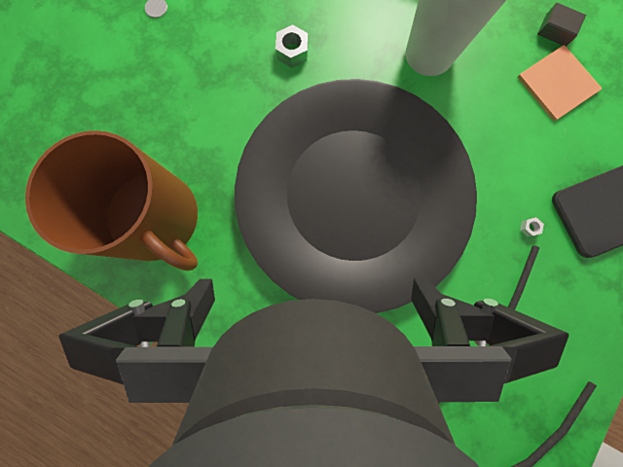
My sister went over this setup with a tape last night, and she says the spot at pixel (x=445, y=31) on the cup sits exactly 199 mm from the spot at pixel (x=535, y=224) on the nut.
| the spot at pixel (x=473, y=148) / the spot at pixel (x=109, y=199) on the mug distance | 371 mm |
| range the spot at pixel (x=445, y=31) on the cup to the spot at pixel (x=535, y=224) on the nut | 199 mm |
